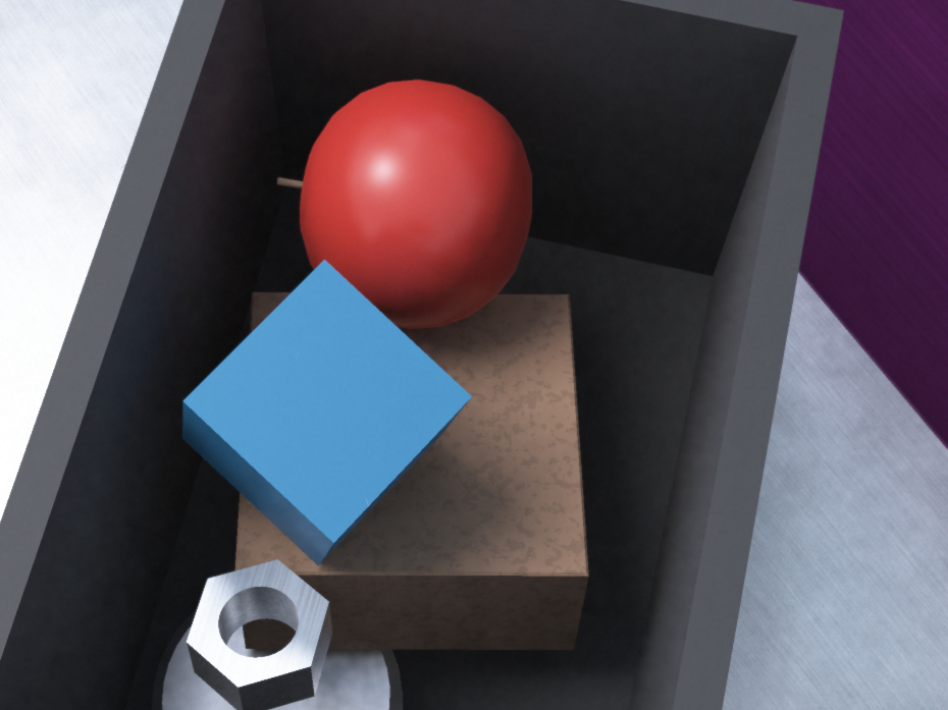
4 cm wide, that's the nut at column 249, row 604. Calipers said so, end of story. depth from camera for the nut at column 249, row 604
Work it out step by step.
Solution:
Physical size ≈ 4.0 cm (given)
Edges: (191, 657), (330, 618)
Apparent size = sqrt((330 - 191)^2 + (657 - 618)^2) = 144 px
Focal length ≈ 1750 px
Depth = focal length * physical size / apparent size = 1750 * 4.0 / 144 = 48.6 cm
